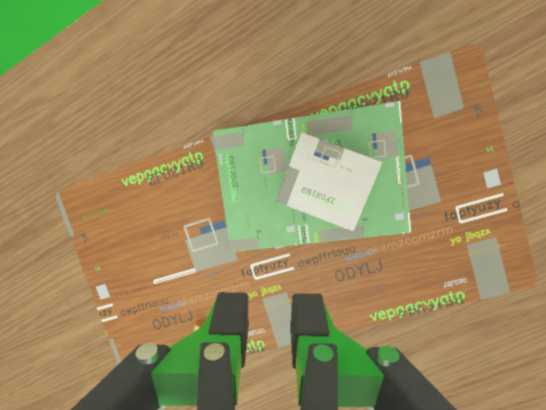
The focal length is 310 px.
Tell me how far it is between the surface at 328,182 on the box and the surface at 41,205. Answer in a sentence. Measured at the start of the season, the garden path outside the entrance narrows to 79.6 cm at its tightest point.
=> It's about 34 cm.
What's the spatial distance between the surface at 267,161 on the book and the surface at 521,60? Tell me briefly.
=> Estimated: 25.8 cm.
